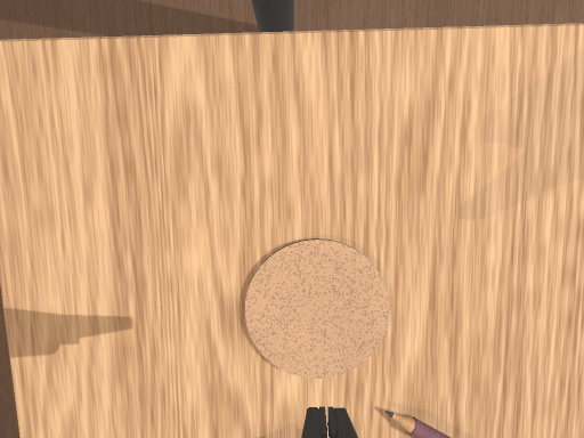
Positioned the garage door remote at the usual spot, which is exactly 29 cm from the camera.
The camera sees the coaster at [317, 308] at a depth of 25 cm.
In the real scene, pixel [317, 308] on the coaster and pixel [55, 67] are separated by 22 cm, point to point.
